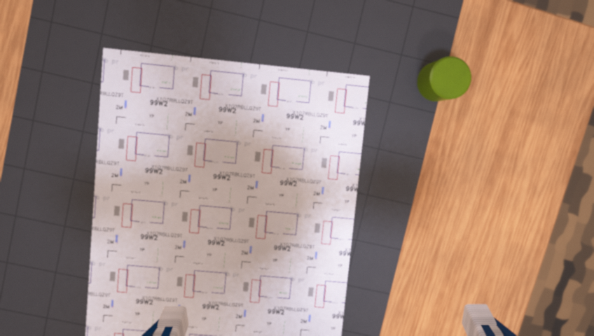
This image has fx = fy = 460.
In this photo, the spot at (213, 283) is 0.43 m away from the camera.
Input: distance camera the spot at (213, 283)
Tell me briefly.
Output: 0.43 m.
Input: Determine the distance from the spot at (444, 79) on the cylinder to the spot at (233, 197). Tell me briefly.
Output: Straight line: 0.213 m.
